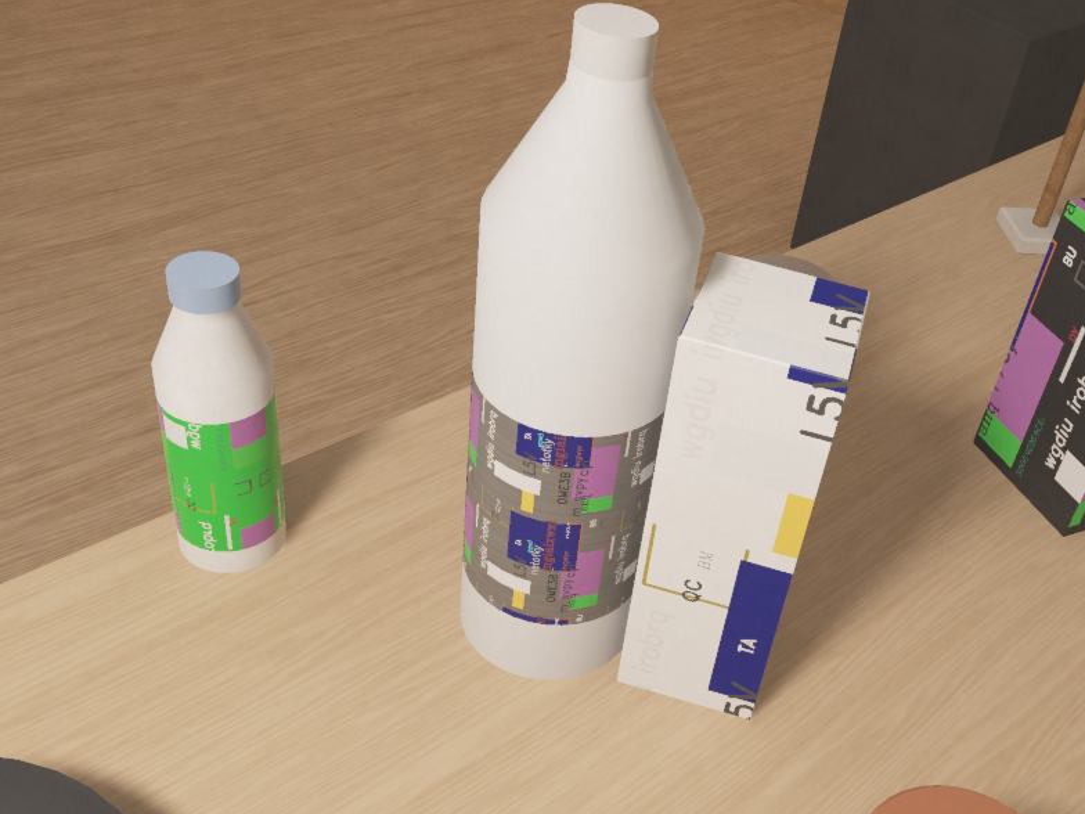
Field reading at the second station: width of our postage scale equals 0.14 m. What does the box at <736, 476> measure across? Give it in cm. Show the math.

Depth ≈ 50.9 cm
Endpoints: (656, 461), (811, 506)
Size in pixels = √((811 - 656)² + (506 - 461)²) = 161 px
Focal length ≈ 1230 px
True size = depth × size in pixels / focal length = 50.9 × 161 / 1230 = 6.7 cm
